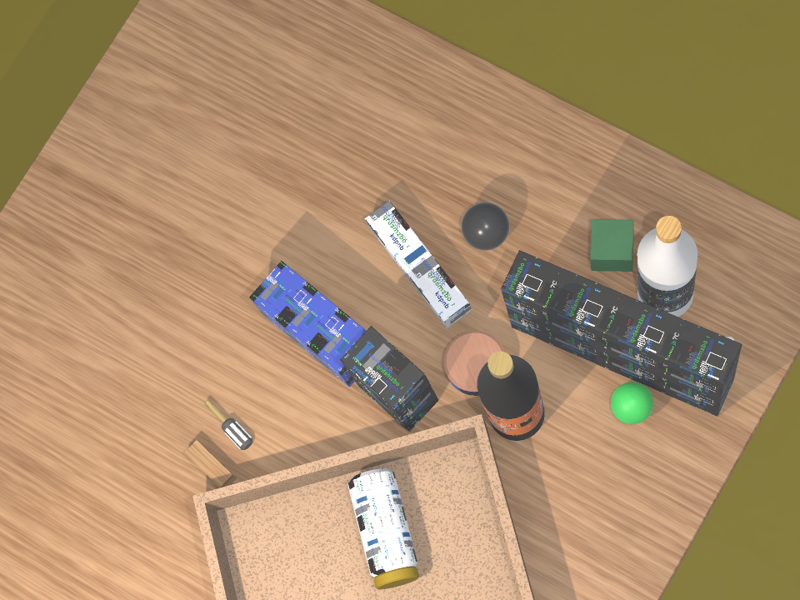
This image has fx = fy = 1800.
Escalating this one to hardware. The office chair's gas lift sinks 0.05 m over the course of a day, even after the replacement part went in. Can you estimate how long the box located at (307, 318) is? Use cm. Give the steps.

Distance from the camera ≈ 241.9 cm
Edges: (264, 280), (348, 350)
Size in the image = √((348 - 264)² + (350 - 280)²) = 109 px
Actual size = distance from the camera · size in the image / focal length = 241.9 · 109 / 1800 = 14.6 cm
